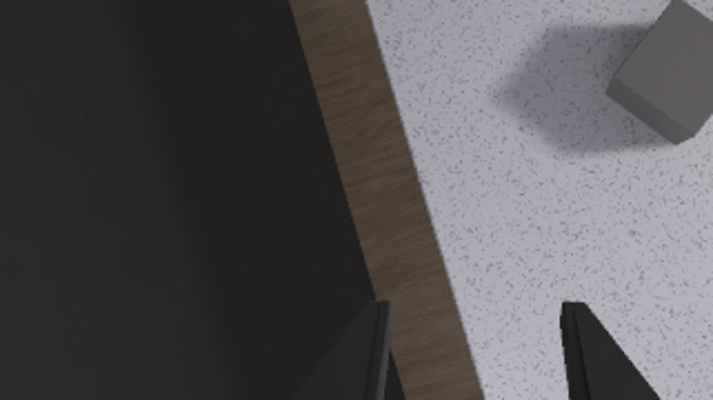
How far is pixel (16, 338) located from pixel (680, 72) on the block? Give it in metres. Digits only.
0.511
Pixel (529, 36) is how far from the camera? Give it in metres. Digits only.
0.383
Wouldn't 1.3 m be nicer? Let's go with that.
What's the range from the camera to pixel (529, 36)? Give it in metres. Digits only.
0.383
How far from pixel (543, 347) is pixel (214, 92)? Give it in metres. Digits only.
0.671
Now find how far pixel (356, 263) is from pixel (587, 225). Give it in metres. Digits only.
0.875
